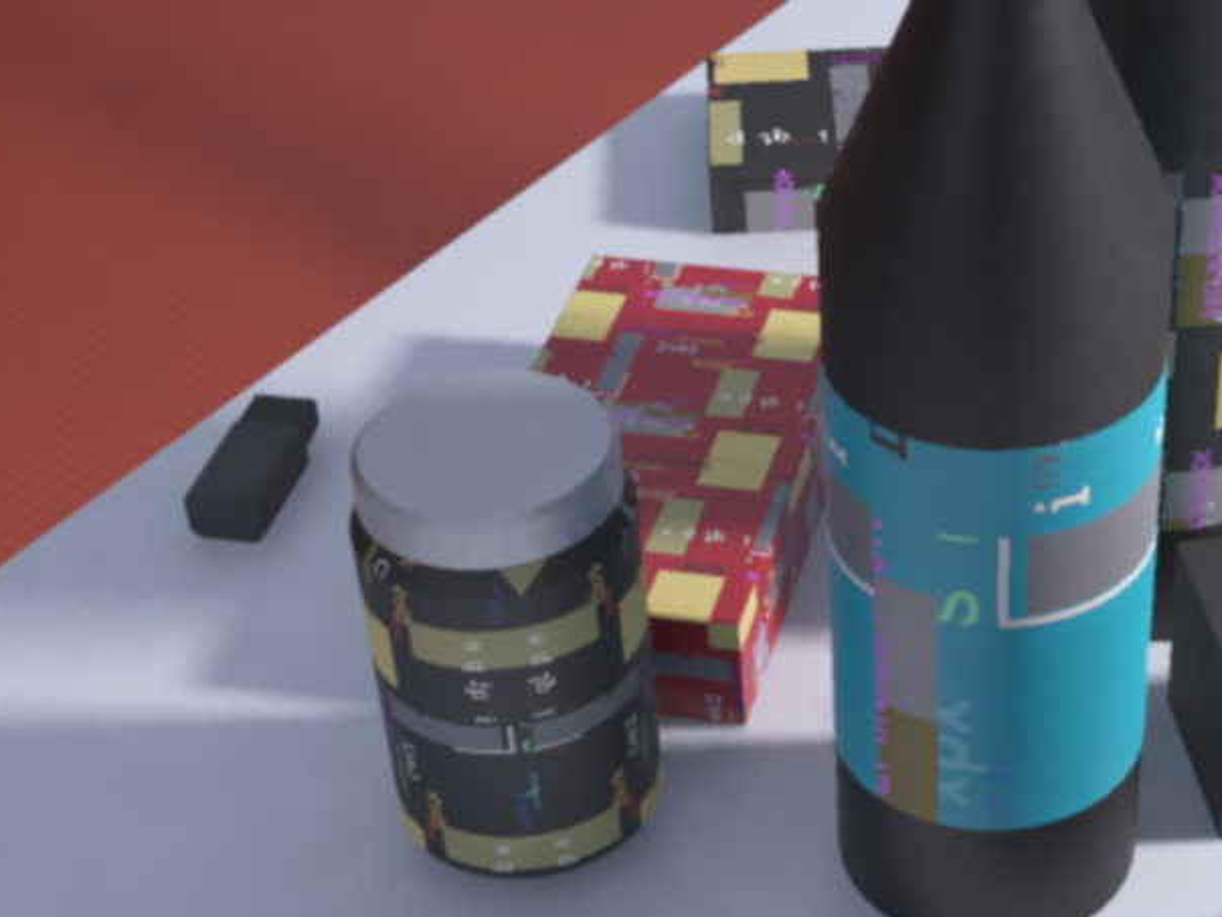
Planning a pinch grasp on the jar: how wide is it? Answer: 6.7 centimetres
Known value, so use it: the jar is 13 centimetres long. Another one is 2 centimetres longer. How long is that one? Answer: 15 centimetres
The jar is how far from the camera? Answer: 59.4 centimetres
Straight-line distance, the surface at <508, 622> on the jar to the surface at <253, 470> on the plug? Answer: 20.6 centimetres
